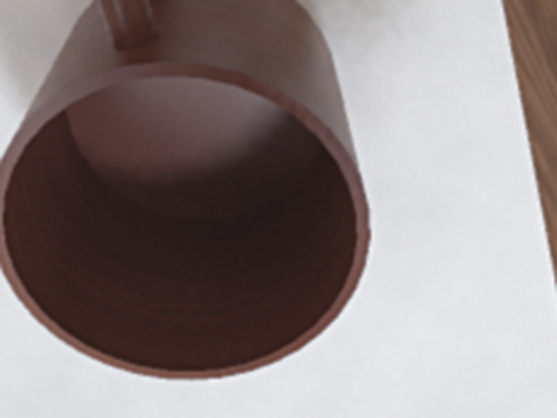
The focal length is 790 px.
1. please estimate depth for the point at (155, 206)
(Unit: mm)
It's roughly 254 millimeters from the lens.
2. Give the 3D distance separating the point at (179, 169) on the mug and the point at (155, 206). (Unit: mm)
Somewhere around 16 millimeters.
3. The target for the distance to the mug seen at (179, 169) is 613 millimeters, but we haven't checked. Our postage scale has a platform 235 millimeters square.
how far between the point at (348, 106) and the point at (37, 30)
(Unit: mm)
The distance is about 94 millimeters.
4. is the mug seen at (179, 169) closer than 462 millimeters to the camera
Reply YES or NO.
YES
